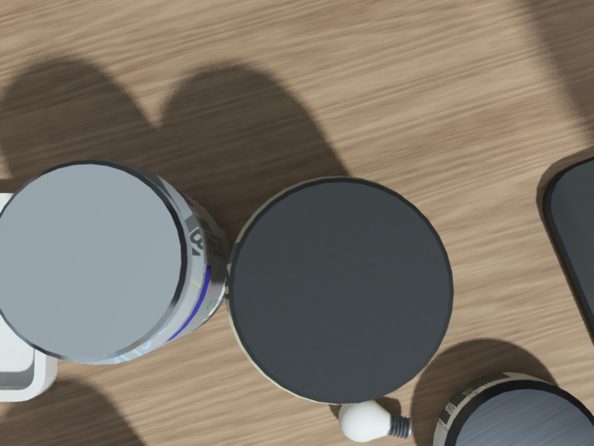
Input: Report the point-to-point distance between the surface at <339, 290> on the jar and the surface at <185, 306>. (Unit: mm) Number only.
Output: 65
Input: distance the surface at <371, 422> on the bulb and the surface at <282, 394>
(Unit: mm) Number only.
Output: 54
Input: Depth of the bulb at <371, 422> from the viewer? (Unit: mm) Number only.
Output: 339
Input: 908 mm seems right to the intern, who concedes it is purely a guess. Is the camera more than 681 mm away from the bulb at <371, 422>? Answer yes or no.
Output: no
